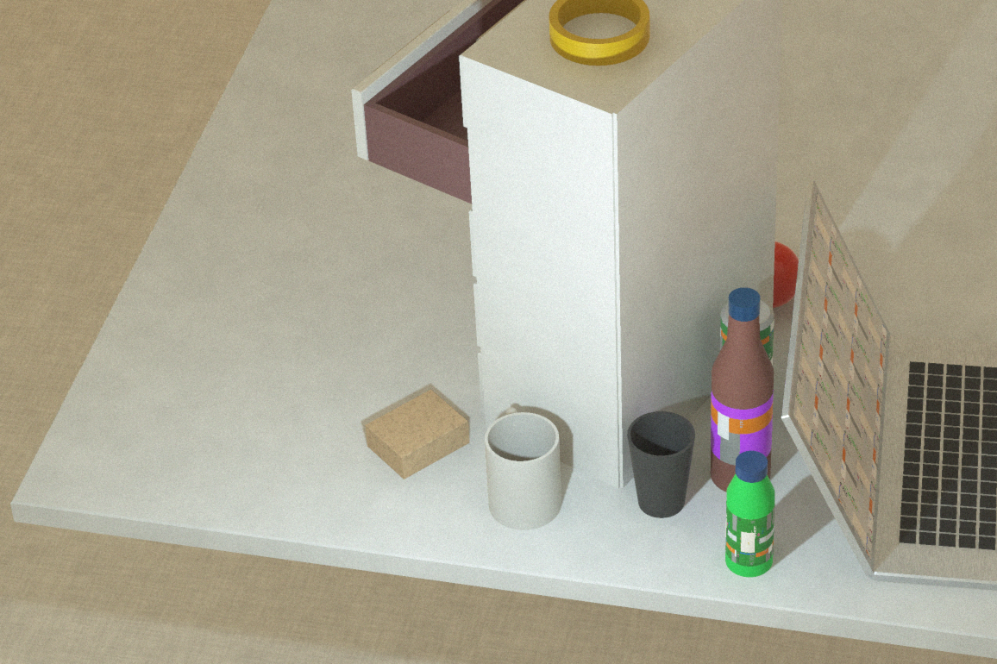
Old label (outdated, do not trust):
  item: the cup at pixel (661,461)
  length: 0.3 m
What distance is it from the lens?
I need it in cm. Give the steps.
Physical size ≈ 10.4 cm
Edges: (661, 411), (661, 517)
Size in the image = 517 - 411 = 106 px
Focal length ≈ 2730 px
Depth = focal length * physical size / size in the image = 2730 * 10.4 / 106 = 267.8 cm
